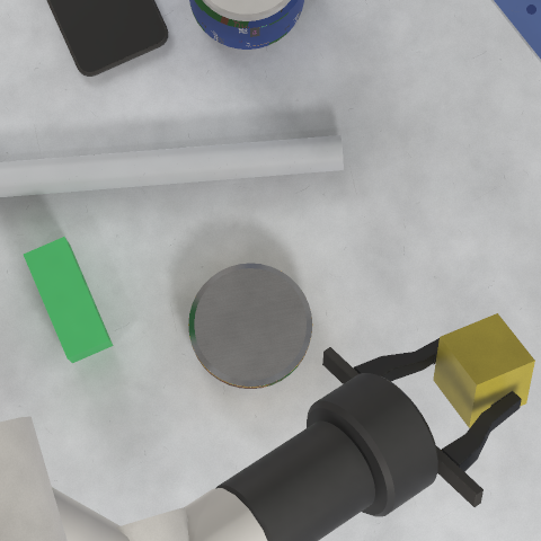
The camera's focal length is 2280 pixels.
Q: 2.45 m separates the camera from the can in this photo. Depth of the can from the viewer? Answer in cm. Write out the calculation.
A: Distance ≈ 245.0 cm (as stated)
No estimate is needed, so the answer is 245.0 cm.
